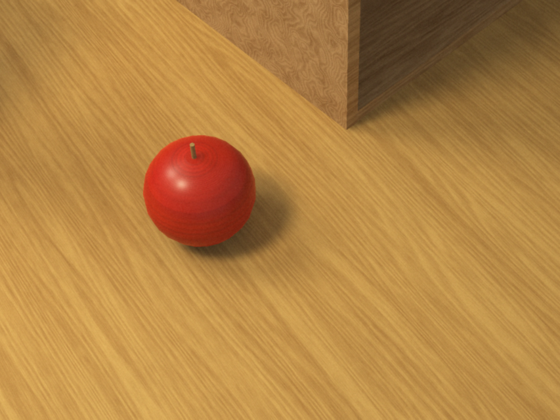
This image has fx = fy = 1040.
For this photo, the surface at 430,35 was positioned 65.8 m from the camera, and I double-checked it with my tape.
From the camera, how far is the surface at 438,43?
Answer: 65.4 cm
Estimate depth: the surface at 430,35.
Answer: I think there's been a mix-up: it looks like 65.8 cm, not 65.8 m.
